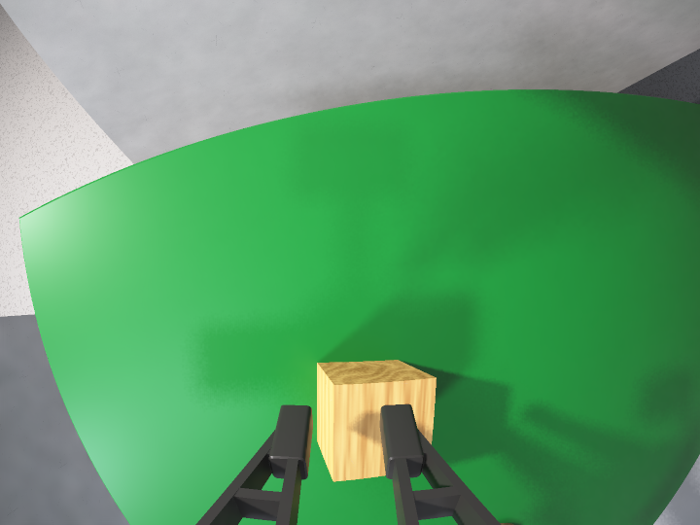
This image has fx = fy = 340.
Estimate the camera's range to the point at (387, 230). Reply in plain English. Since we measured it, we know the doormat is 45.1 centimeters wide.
Along the camera's viewing axis, the point at (387, 230) is 17.9 centimeters out.
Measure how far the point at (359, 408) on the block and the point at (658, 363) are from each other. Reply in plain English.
Straight-line distance, the point at (359, 408) on the block to the point at (658, 363): 36.1 centimeters.
